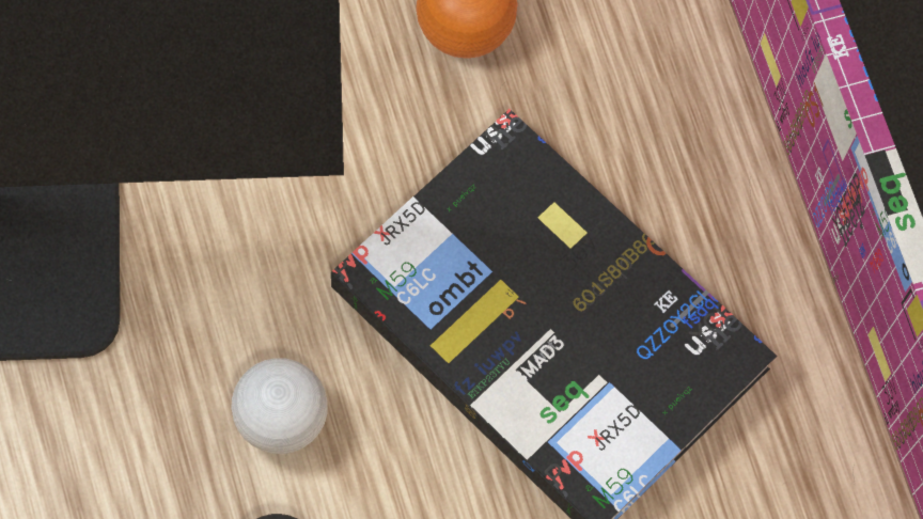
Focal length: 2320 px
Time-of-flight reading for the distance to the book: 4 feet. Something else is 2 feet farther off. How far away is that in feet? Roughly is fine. That would be 6 feet.
